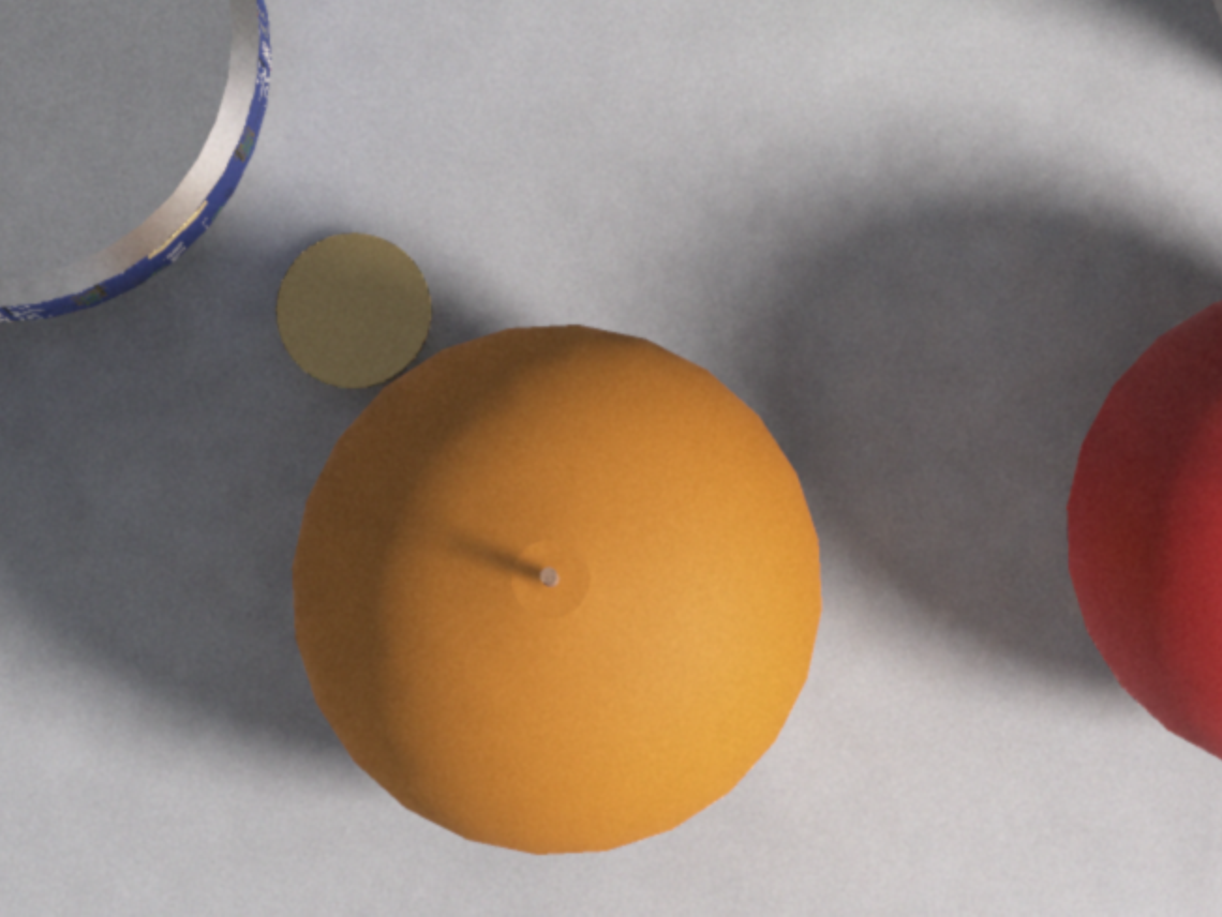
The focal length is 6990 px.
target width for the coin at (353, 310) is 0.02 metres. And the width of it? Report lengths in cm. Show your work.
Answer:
Distance from the camera ≈ 112.9 cm
Edge pixels: (276, 310), (430, 310)
Size in the image = 430 − 276 = 154 px
Real size = distance from the camera × size in the image / focal length = 112.9 × 154 / 6990 = 2.5 cm
